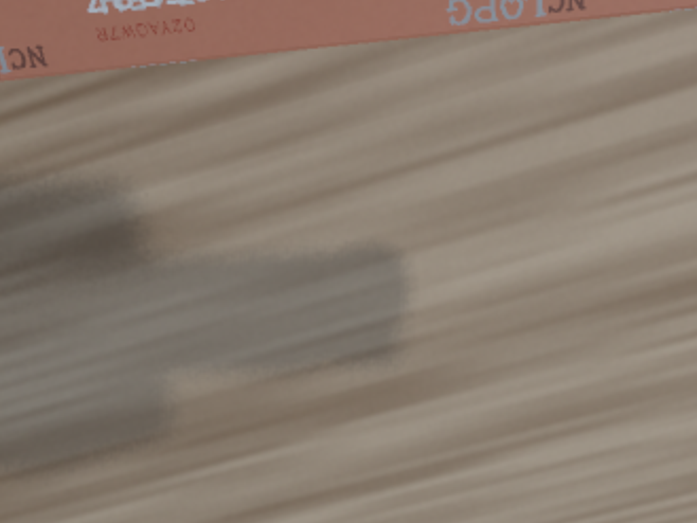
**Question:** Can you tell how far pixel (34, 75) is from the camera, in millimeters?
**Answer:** The camera is separated from pixel (34, 75) by 178 mm.

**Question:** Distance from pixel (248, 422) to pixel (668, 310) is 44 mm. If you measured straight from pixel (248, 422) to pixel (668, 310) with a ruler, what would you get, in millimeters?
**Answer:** The straight-line distance between pixel (248, 422) and pixel (668, 310) is 44 mm.

